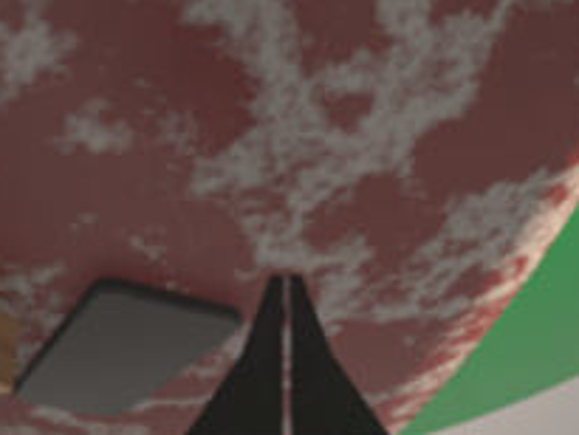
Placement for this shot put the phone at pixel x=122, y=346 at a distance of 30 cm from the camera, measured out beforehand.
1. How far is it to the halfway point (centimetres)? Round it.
That would be 15 cm.
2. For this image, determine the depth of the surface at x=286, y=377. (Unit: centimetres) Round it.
That's 42 cm.
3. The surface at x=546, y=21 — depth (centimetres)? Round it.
That's 19 cm.
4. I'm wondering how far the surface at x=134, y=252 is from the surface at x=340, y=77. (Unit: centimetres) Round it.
Straight line: 14 cm.
